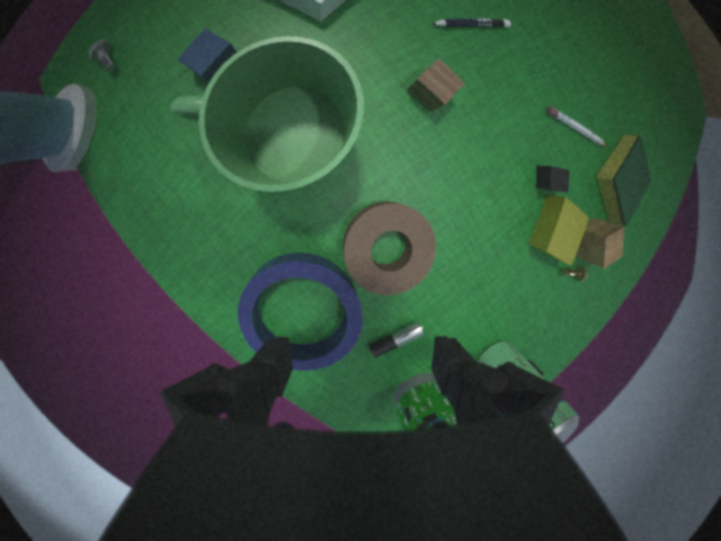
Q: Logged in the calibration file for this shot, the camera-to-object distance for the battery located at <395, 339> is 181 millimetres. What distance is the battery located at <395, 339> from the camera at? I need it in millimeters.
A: 181 mm
